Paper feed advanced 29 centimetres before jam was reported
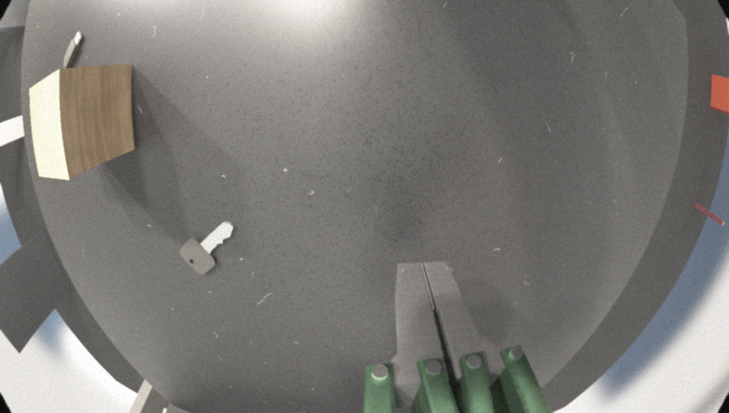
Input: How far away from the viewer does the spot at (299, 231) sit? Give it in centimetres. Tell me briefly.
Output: 13 centimetres or so.
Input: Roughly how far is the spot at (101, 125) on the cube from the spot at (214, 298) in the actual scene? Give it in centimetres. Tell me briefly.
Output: It comes to 14 centimetres.
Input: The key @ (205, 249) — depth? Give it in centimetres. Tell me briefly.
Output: Estimated at 13 centimetres.
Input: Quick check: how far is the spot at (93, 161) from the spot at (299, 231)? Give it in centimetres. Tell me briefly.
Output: It comes to 12 centimetres.
